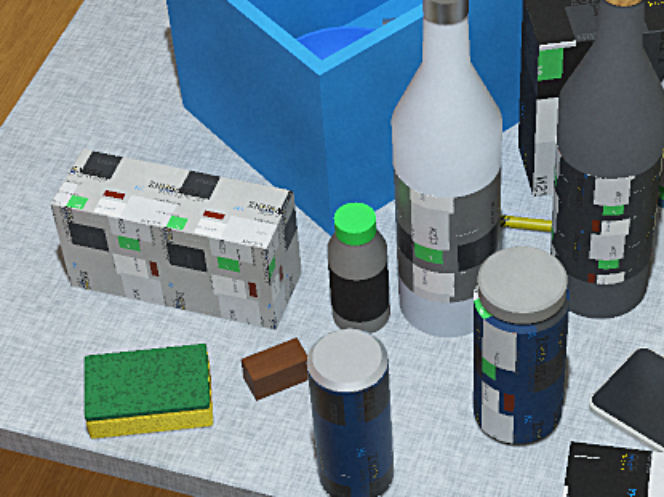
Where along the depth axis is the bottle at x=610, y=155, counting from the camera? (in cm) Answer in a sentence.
The camera sees the bottle at x=610, y=155 at a depth of 123.6 centimetres.

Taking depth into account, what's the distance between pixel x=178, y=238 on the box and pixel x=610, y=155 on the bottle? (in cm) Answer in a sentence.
Pixel x=178, y=238 on the box and pixel x=610, y=155 on the bottle are 32 centimetres apart.

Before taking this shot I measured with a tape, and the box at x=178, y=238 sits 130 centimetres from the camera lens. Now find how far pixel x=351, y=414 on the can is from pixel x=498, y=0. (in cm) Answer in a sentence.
Taking depth into account, pixel x=351, y=414 on the can and pixel x=498, y=0 are 37.6 centimetres apart.

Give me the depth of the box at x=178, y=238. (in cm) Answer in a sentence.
The box at x=178, y=238 sits 130 centimetres from the camera.

